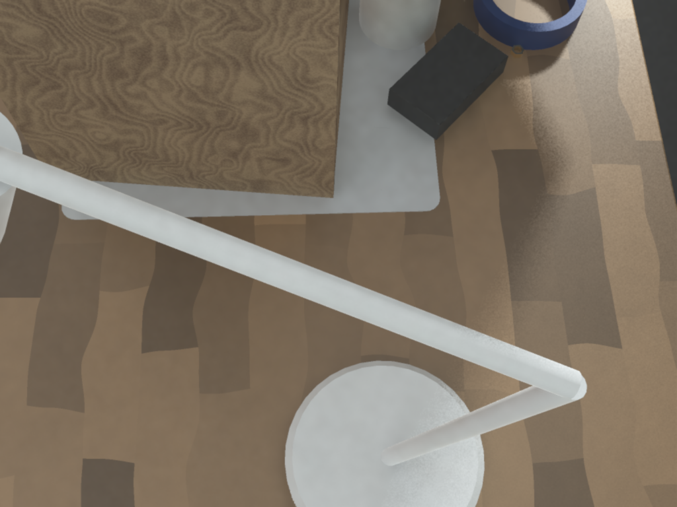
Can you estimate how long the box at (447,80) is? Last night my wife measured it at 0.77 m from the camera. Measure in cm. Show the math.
Distance: about 77.0 cm (given)
Edges: (408, 119), (485, 40)
Apparent size = sqrt((485 - 408)^2 + (119 - 40)^2) = 110 px
Focal length: about 830 px
Physical size = distance * apparent size / focal length = 77.0 * 110 / 830 = 10.2 cm
